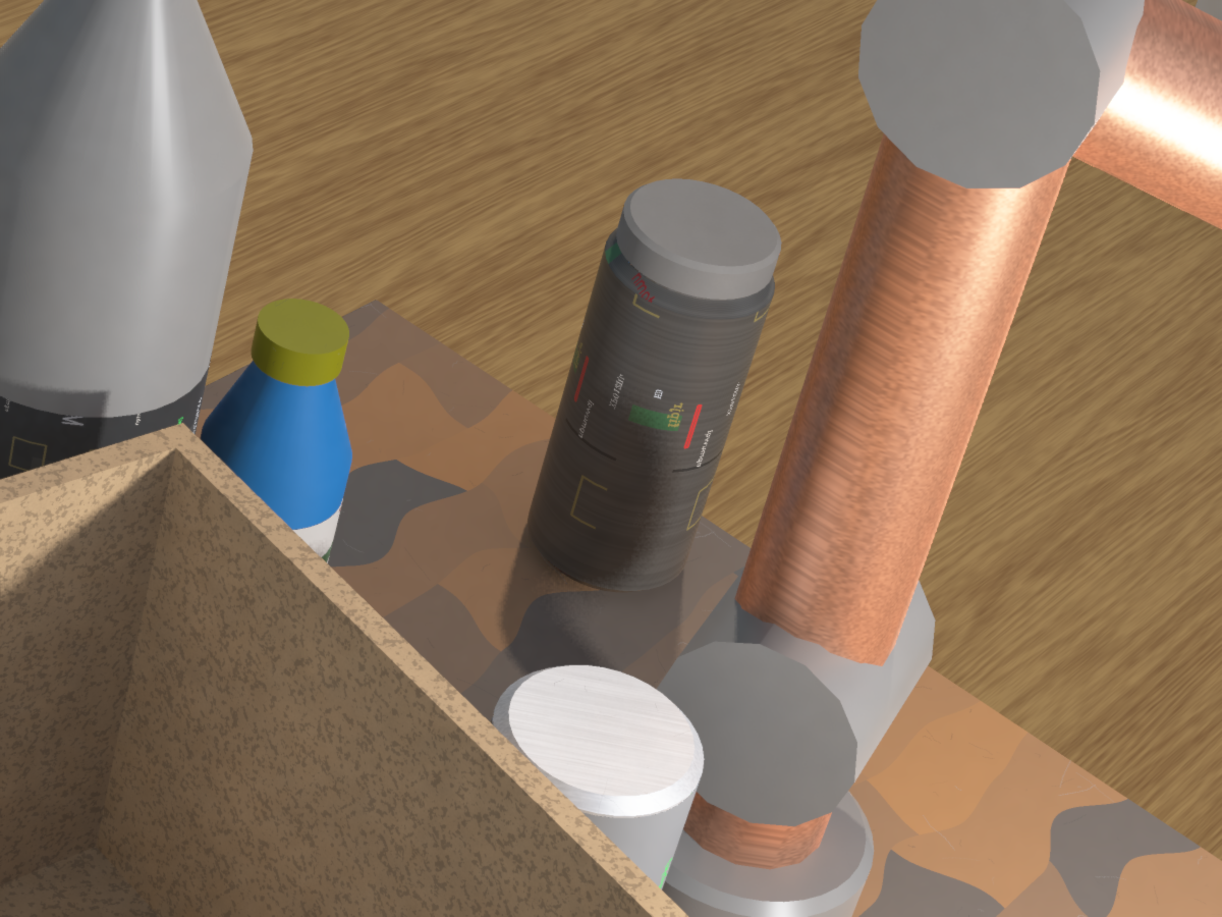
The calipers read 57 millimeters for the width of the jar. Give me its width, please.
57 millimeters
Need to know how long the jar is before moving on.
146 millimeters
